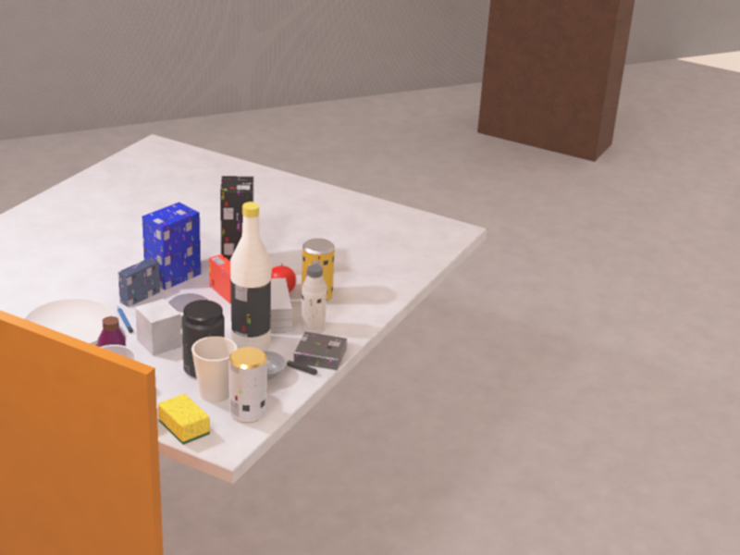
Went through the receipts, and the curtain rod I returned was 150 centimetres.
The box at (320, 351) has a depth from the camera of 235 centimetres.
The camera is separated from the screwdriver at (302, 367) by 232 centimetres.
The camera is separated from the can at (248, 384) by 214 centimetres.
